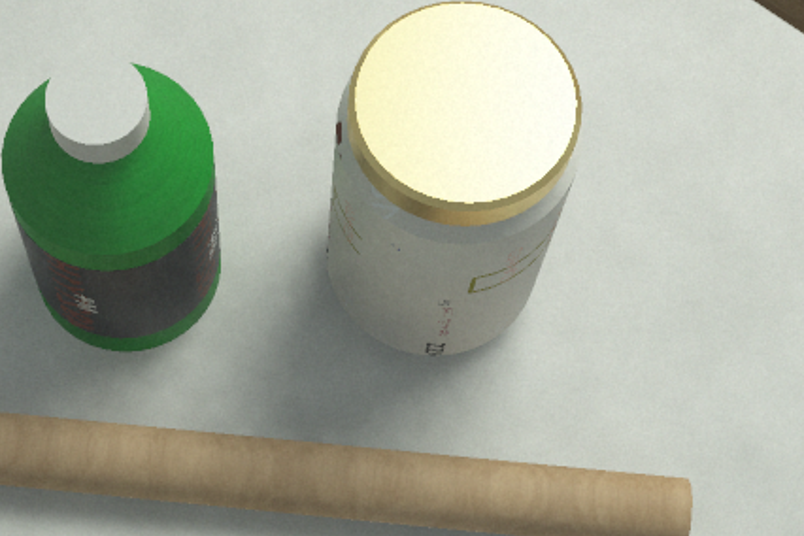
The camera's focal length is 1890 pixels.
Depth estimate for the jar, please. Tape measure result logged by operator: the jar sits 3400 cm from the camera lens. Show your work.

3400 cm can't be right, so I'll go by the picture.
True size ~ 7.2 cm
Endpoints: (332, 168), (569, 188)
Size in pixels = sqrt((569 - 332)**2 + (188 - 168)**2) = 238 px
Depth = focal length * true size / size in pixels = 1890 * 7.2 / 238 = 57.2 cm
